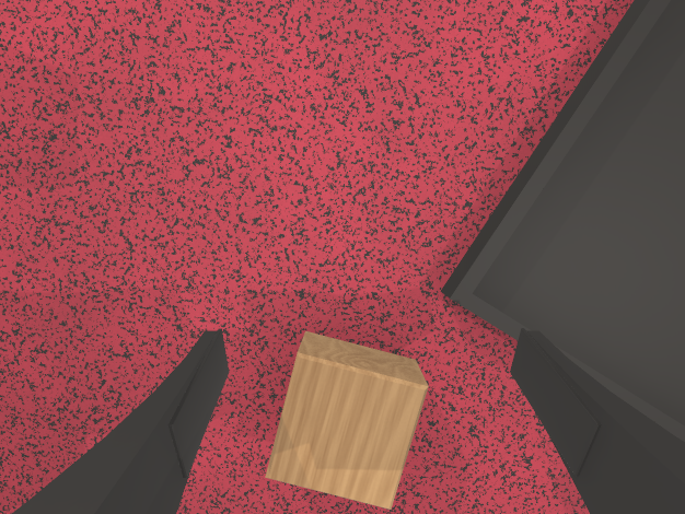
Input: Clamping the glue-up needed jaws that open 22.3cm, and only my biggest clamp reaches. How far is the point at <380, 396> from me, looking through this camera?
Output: 11.9cm
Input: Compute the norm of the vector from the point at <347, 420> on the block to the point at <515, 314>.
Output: 7.6cm
